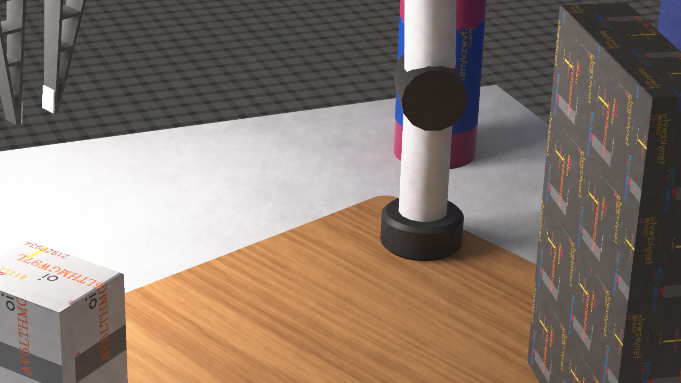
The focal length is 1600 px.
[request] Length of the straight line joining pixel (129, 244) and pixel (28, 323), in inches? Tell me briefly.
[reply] Straight line: 17 inches.
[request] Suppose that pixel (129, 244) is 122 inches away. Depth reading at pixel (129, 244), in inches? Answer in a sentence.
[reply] That's 122 inches.
